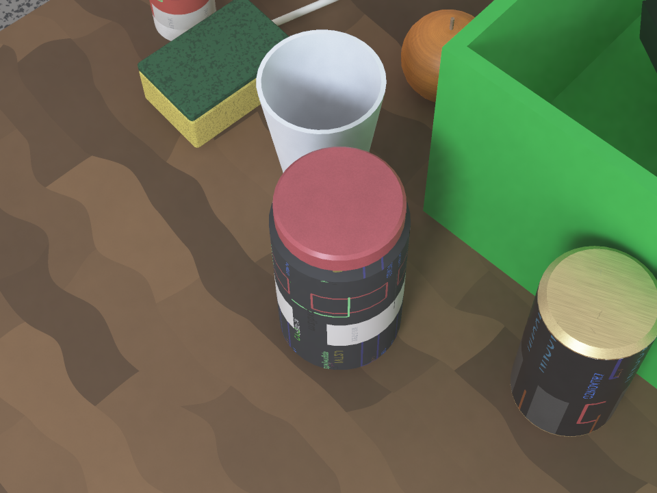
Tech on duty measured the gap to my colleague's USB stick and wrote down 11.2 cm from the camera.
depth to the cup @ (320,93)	76.6 cm
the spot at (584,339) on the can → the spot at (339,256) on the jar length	13.1 cm
